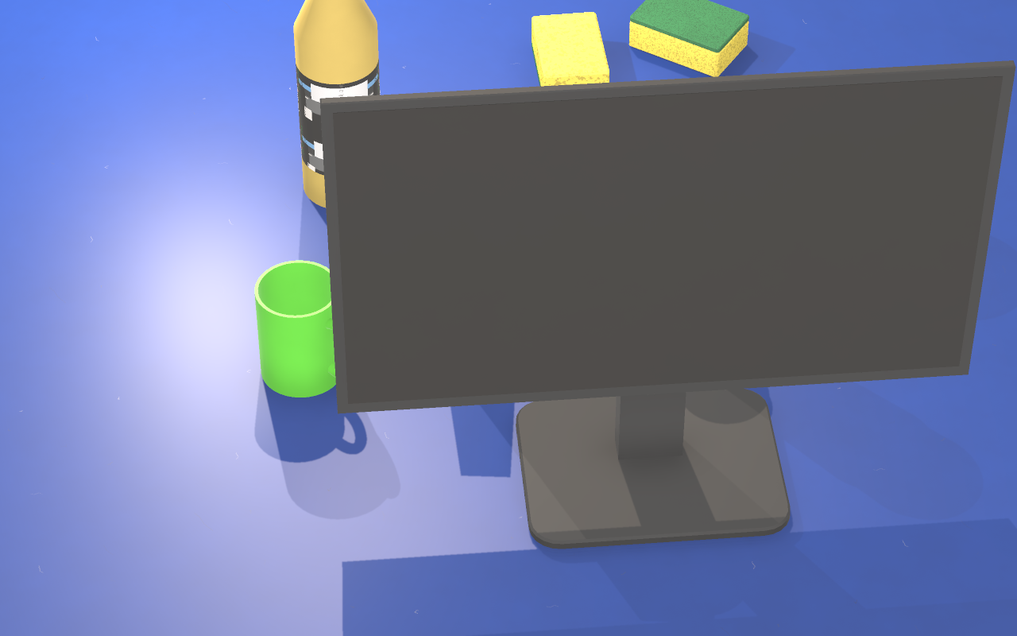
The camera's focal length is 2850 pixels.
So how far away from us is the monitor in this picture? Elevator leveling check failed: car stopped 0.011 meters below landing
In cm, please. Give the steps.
Actual size ≈ 52.5 cm
Opposite edges: (333, 329), (979, 294)
Apparent size = √((979 - 333)² + (329 - 294)²) = 647 px
Distance from the camera = focal length × actual size / apparent size = 2850 × 52.5 / 647 = 231.3 cm
